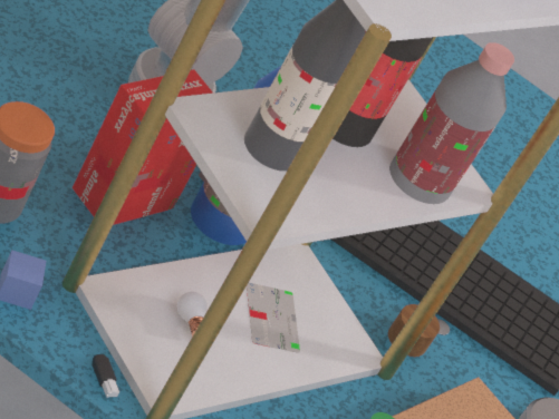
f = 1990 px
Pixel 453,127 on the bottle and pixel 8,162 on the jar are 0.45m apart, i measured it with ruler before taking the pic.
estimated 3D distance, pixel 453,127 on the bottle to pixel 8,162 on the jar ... 0.45m
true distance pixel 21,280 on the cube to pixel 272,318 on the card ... 0.28m
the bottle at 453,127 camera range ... 1.82m
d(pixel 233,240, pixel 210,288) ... 0.09m
